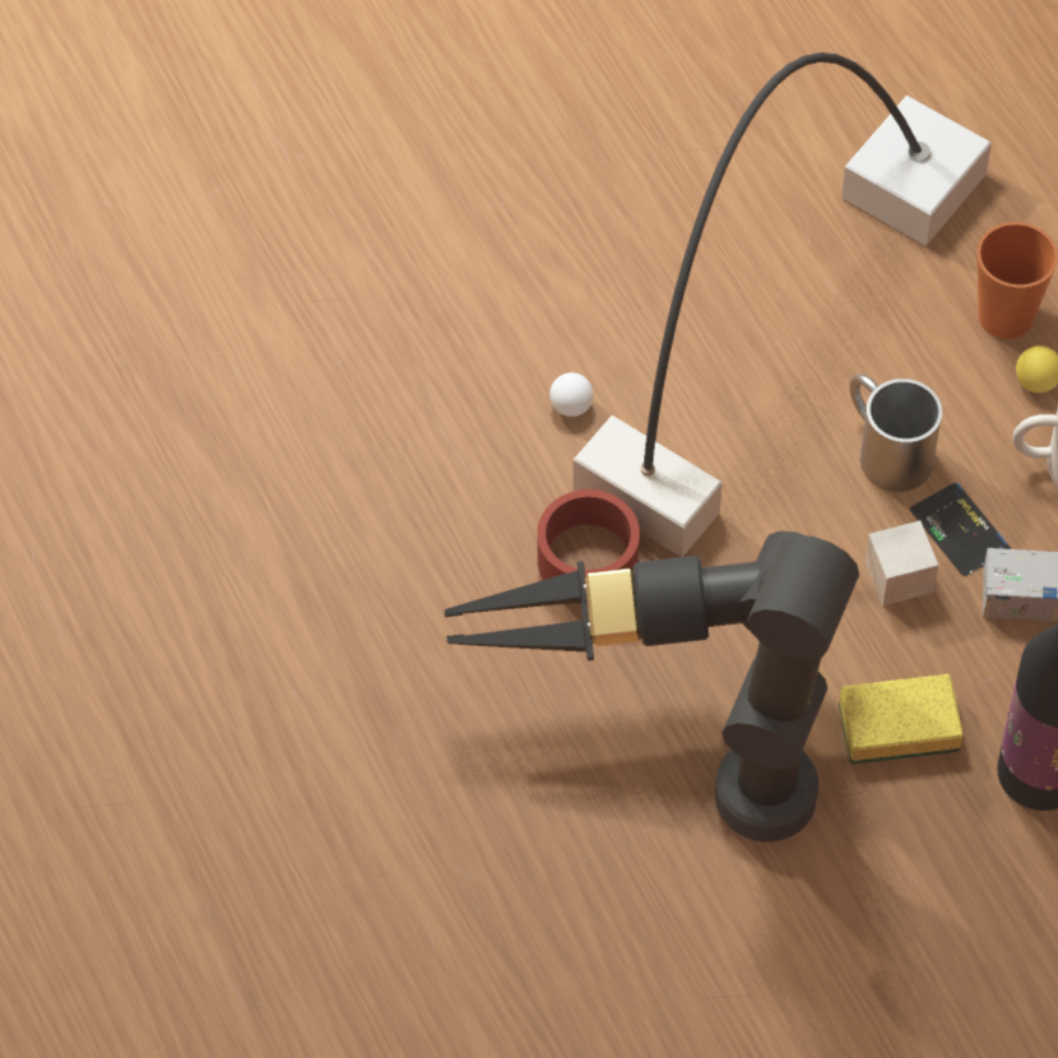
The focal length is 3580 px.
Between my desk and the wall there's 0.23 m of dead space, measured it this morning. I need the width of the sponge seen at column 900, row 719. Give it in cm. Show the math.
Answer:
Distance from the camera ≈ 310.2 cm
Edges: (896, 681), (905, 757)
Apparent span = √((905 - 896)² + (757 - 681)²) = 77 px
Actual span = distance from the camera · apparent span / focal length = 310.2 · 77 / 3580 = 6.7 cm
